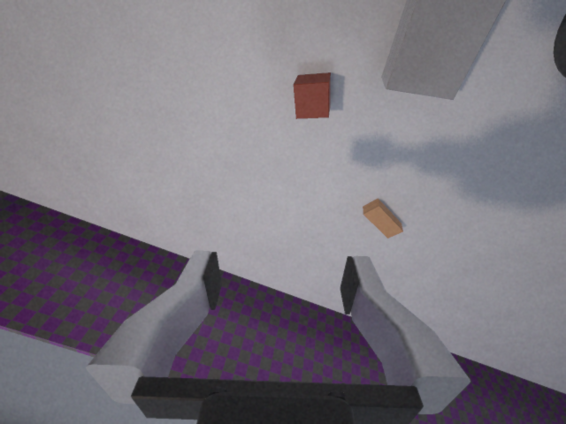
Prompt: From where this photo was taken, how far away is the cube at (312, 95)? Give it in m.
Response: Around 0.213 m.

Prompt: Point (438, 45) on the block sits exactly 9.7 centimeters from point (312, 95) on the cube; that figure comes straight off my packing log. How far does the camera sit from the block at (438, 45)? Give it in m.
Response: Around 0.186 m.

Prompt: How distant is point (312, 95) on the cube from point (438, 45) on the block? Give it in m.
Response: 0.097 m.

